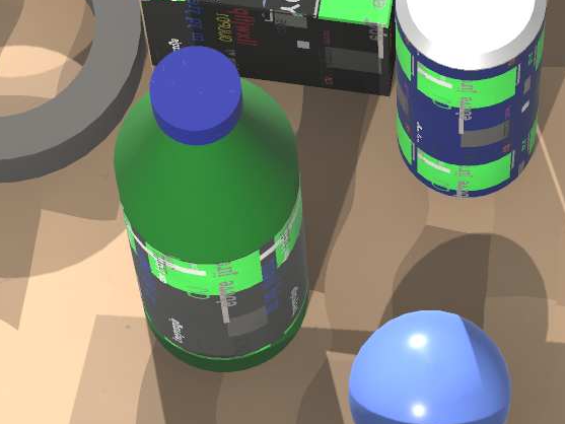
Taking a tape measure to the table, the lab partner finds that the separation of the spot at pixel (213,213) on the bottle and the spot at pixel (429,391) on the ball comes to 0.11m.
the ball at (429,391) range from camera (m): 1.17
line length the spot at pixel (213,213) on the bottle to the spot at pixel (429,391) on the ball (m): 0.11
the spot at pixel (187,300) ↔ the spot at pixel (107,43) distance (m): 0.12
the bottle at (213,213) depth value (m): 1.1
